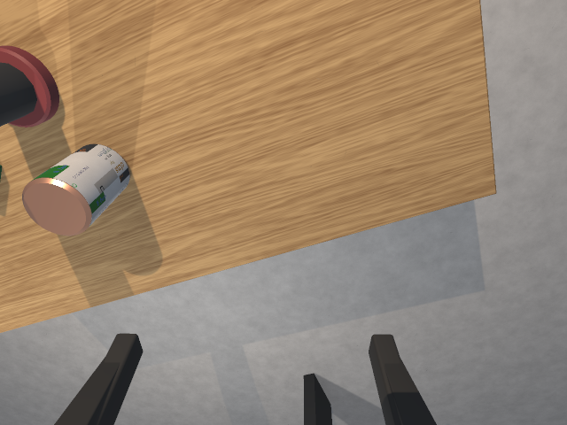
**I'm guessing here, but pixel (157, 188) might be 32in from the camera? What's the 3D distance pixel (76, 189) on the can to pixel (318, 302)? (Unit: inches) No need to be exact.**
I'd say 47in.

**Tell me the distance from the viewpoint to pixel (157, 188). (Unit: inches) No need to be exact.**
Approximately 19in.

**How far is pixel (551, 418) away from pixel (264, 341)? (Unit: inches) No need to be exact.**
Around 61in.

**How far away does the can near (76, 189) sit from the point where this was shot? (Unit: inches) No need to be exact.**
15in.

